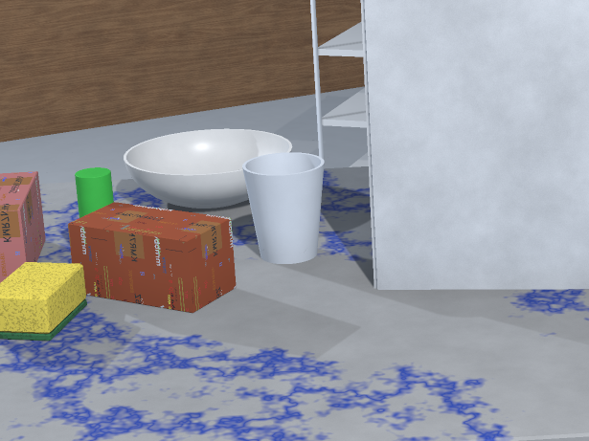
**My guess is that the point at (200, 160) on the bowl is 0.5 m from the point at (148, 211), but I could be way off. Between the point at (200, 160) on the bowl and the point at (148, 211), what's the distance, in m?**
Approximately 0.3 m.

